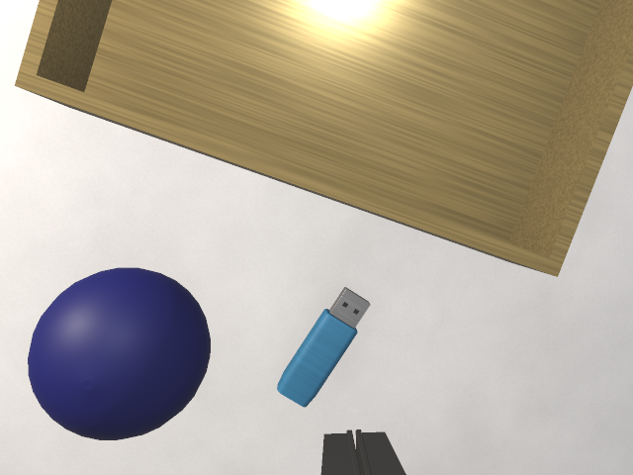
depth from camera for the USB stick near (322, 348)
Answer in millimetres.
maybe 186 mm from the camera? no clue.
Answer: 174 mm
